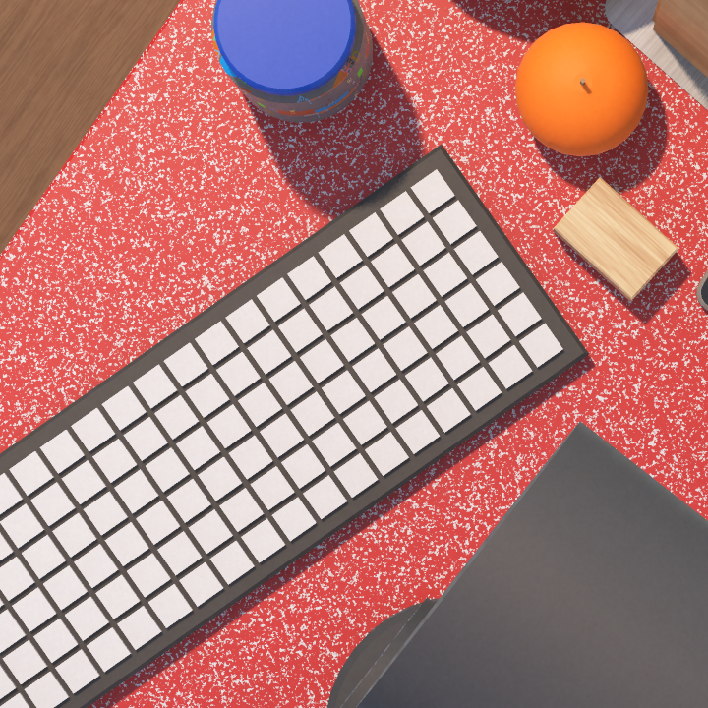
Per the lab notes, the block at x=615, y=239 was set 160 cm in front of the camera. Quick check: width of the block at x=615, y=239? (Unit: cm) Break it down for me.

Depth: about 160.0 cm (from the question)
Opposite edges: (591, 266), (639, 212)
Apparent size = sqrt((639 - 591)^2 + (266 - 212)^2) = 72 px
Focal length: about 3190 px
True size = depth * apparent size / focal length = 160.0 * 72 / 3190 = 3.6 cm
